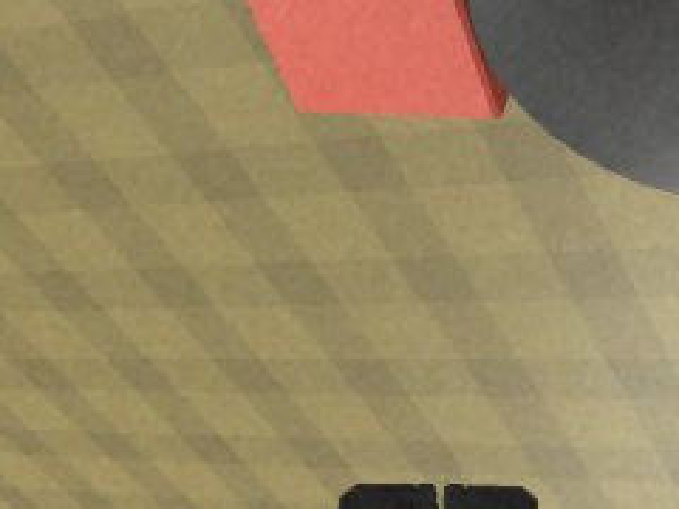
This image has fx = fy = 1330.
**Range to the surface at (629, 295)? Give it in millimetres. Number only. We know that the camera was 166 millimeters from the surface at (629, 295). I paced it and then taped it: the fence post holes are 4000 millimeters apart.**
166

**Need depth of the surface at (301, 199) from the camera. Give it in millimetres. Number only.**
175

